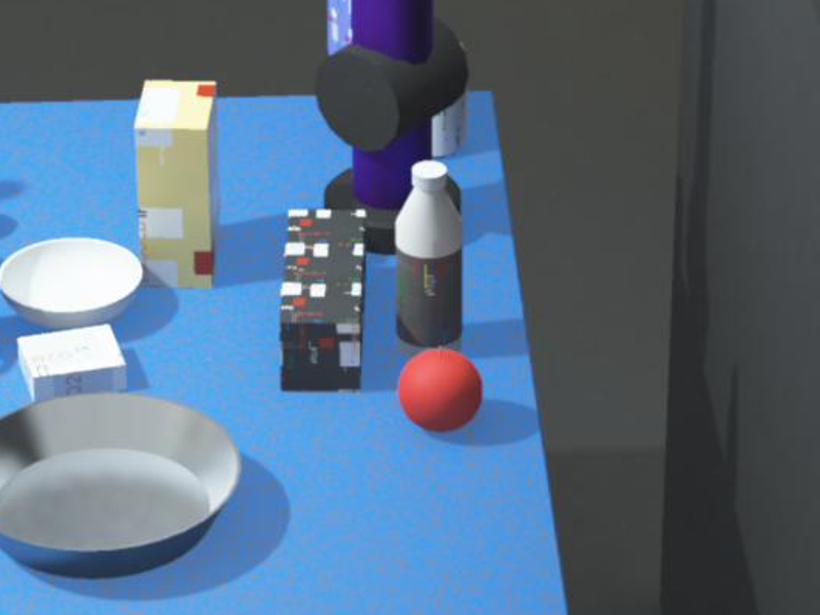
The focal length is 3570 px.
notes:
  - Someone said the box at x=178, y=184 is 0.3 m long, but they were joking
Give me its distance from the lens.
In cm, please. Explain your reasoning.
Actual size ≈ 19.0 cm
Opposite edges: (174, 83), (181, 287)
Size in the image = √((181 − 174)² + (287 − 83)²) = 204 px
Distance = focal length × actual size / size in the image = 3570 × 19.0 / 204 = 332.5 cm
